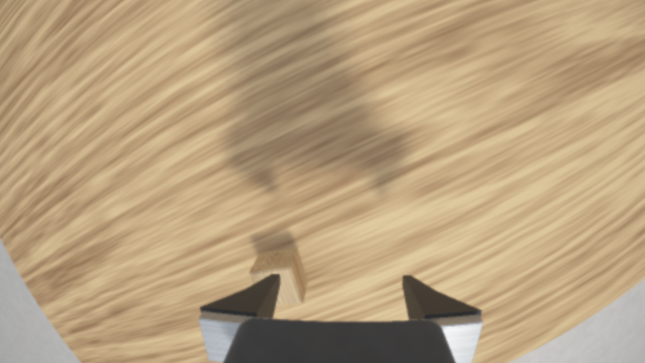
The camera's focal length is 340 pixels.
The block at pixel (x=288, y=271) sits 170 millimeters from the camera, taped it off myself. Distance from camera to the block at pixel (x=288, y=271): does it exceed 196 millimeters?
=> no
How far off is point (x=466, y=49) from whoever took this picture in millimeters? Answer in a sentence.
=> Seen from the camera, point (x=466, y=49) lies at a depth of 155 millimeters.
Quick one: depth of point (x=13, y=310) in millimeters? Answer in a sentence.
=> Point (x=13, y=310) has a depth from the camera of 1341 millimeters.
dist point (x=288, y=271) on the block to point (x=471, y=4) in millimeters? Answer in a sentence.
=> The direct distance between point (x=288, y=271) on the block and point (x=471, y=4) works out to 168 millimeters.
